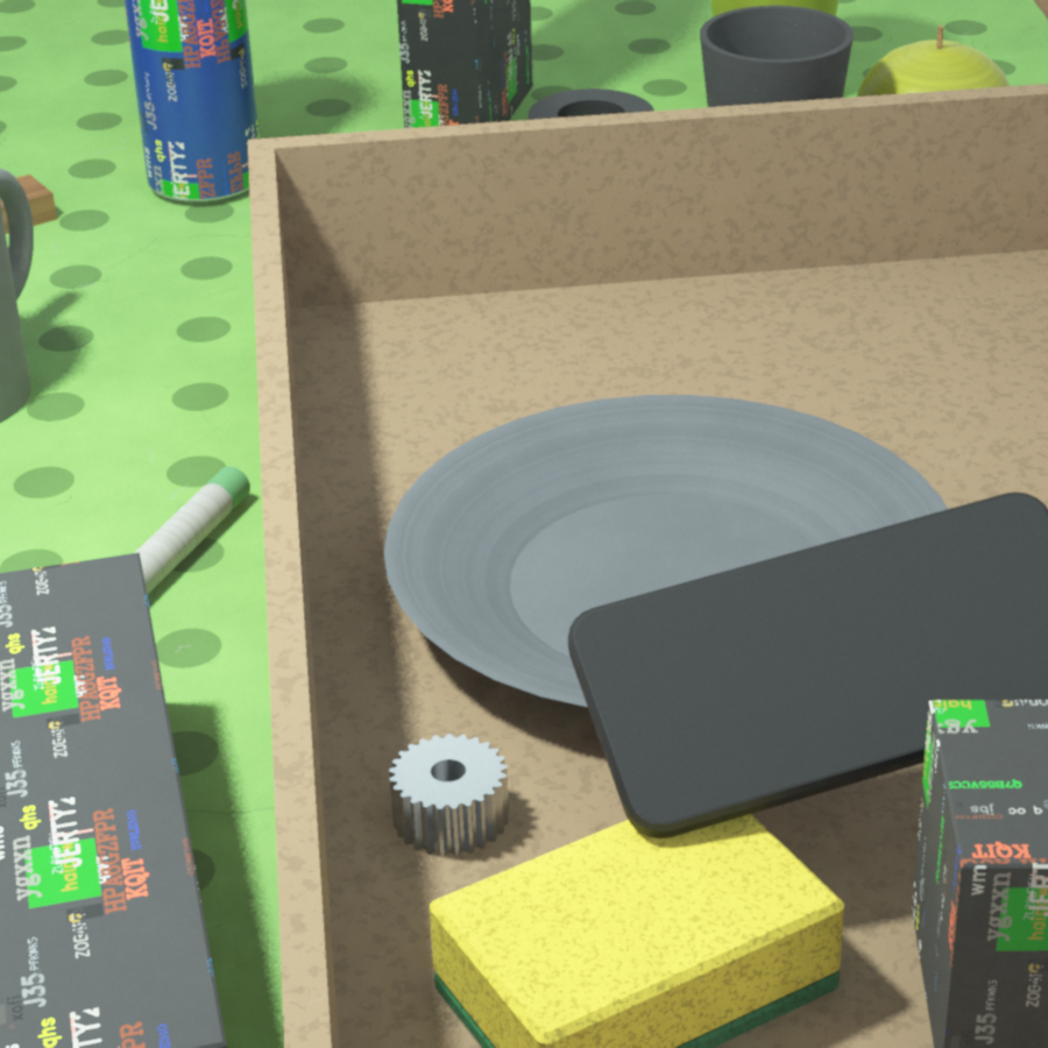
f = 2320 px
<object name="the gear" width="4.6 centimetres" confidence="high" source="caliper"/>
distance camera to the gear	92.4 centimetres
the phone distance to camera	89.7 centimetres
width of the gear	4.6 centimetres
